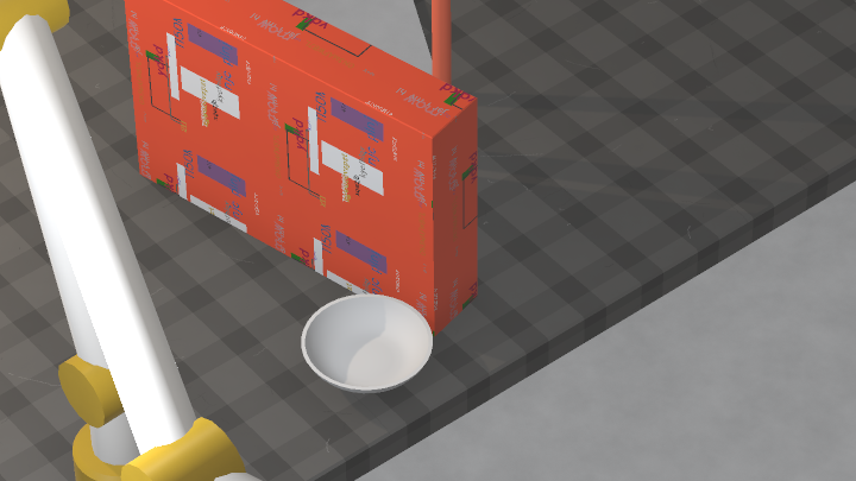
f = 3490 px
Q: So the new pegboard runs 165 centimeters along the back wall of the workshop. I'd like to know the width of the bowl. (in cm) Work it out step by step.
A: Depth ≈ 260.9 cm
Edge pixels: (301, 343), (432, 343)
Size in pixels = 432 − 301 = 131 px
Physical size = depth × size in pixels ÷ focal length = 260.9 × 131 ÷ 3490 = 9.8 cm
